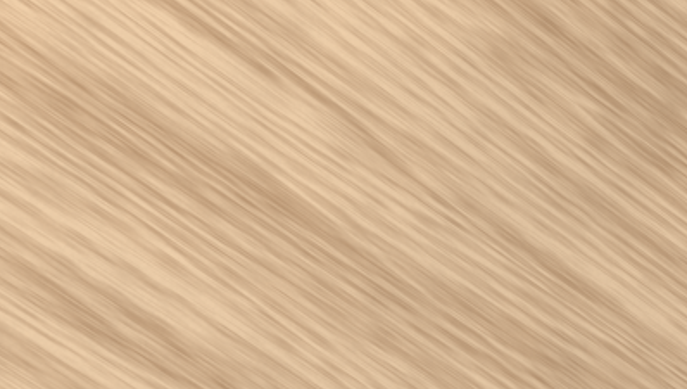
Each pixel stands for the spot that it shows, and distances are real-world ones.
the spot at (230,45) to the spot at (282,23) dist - 1.3 centimetres
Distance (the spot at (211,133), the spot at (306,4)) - 3.7 centimetres
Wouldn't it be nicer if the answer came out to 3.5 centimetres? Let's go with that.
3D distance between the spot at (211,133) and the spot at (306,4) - 3.7 centimetres
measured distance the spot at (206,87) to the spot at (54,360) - 6.7 centimetres
